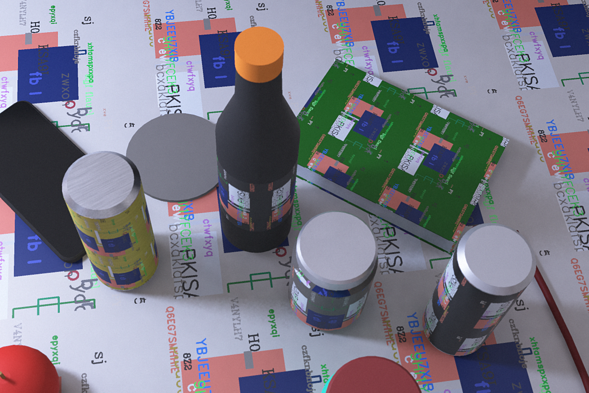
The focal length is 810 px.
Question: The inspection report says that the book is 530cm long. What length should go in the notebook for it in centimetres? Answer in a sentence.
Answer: Roughly 17.3cm. The 530cm figure must have the wrong number or unit.

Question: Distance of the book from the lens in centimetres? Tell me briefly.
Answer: Close to 70.4cm.

